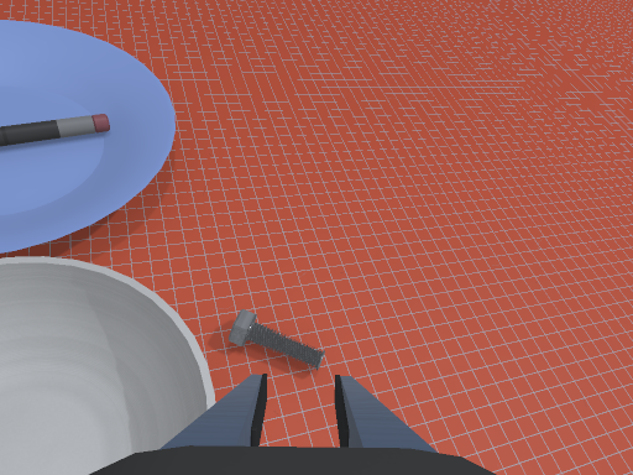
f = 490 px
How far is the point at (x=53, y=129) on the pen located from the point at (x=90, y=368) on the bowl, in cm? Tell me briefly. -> ~14.3 centimeters
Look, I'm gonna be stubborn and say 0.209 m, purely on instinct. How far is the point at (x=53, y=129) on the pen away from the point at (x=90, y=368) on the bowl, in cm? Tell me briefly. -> I get 14.3 centimeters.
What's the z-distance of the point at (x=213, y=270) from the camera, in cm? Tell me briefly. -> It's about 25.1 centimeters away.
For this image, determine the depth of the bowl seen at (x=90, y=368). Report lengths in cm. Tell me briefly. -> Depth: 20 centimeters.
